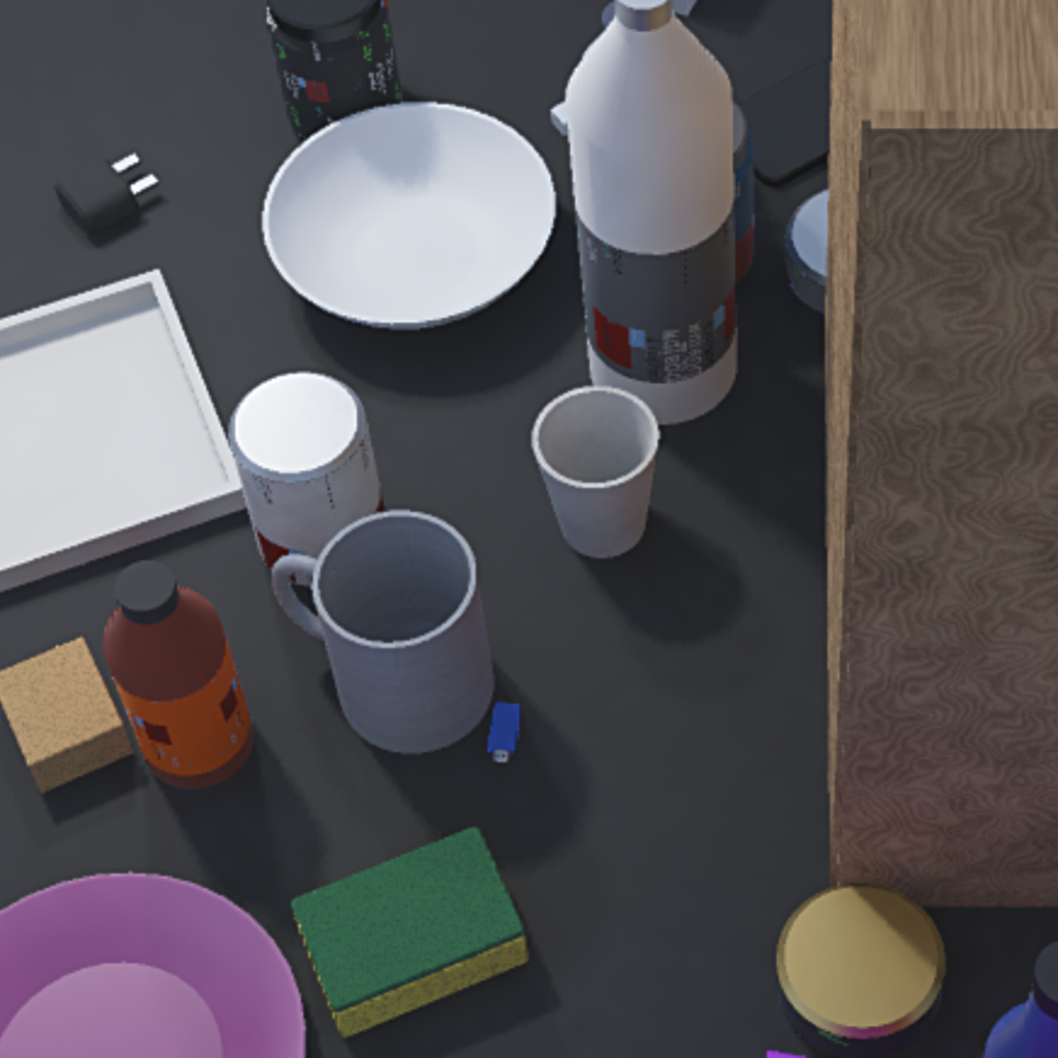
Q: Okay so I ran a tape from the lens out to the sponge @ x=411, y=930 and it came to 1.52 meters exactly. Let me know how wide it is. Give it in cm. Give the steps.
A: Distance from the camera = 152.0 cm (given)
Edges: (316, 969), (505, 892)
Size in pixels = √((505 - 316)² + (969 - 892)²) = 204 px
Focal length ≈ 2680 px
True size = distance from the camera · size in pixels / focal length = 152.0 · 204 / 2680 = 11.6 cm
